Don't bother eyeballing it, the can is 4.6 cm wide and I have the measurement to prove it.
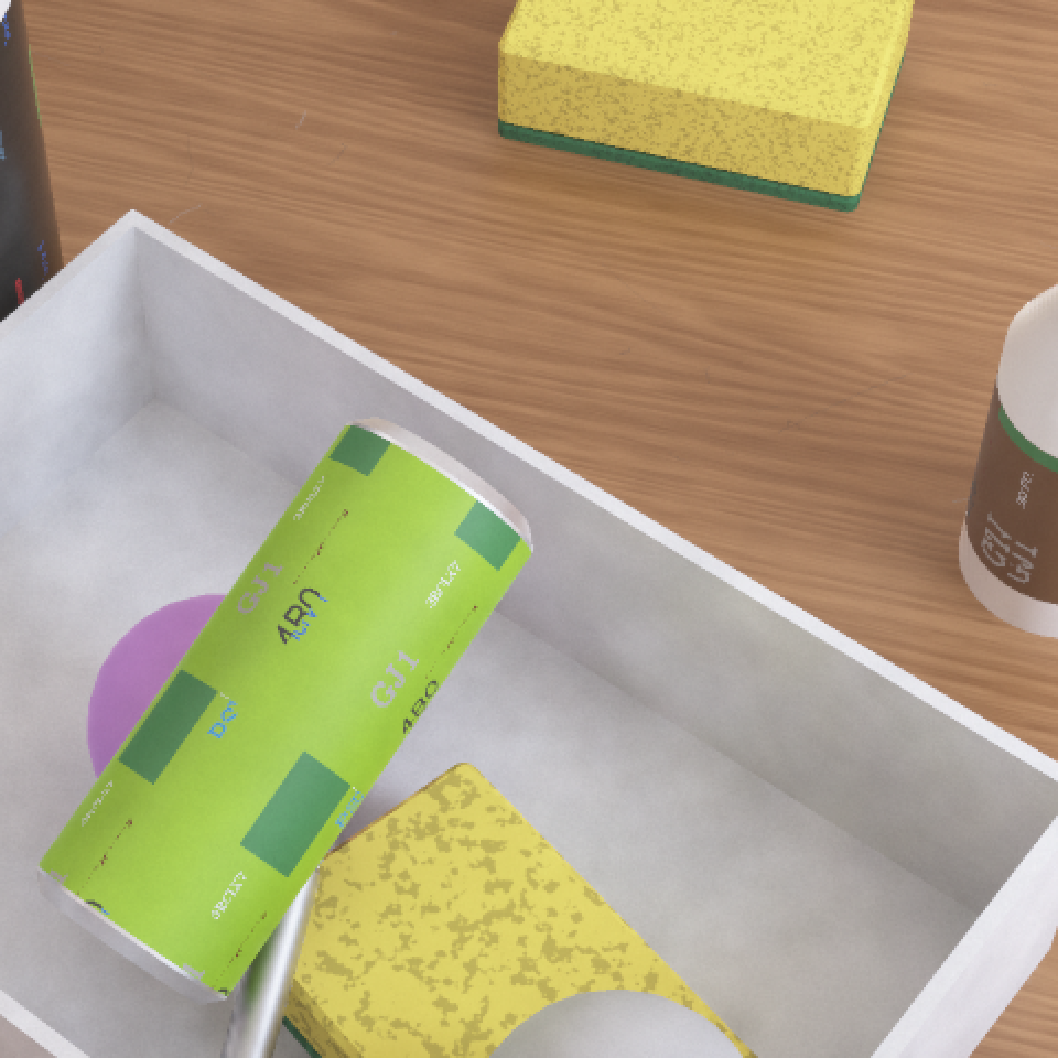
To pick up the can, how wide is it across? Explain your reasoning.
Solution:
True size: about 4.6 cm (given)
So the width is 4.6 cm.
